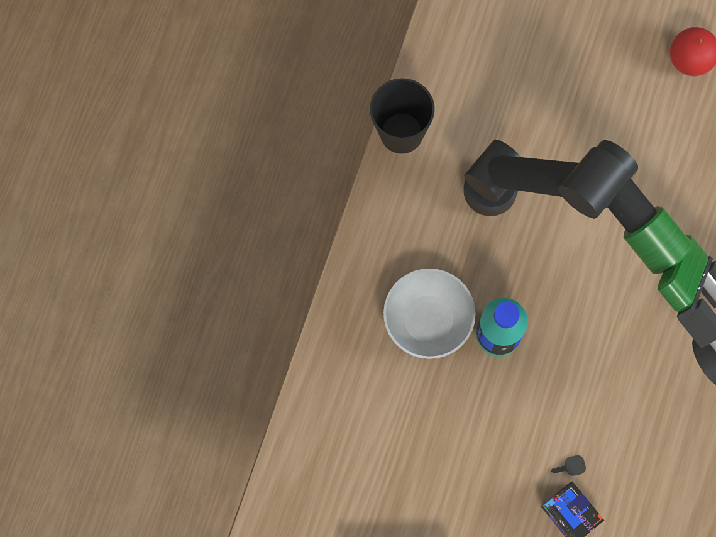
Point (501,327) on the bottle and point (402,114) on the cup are 0.36 meters apart.
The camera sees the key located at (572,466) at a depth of 1.75 meters.
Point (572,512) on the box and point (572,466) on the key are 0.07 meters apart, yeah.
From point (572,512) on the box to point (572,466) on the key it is 0.07 meters.
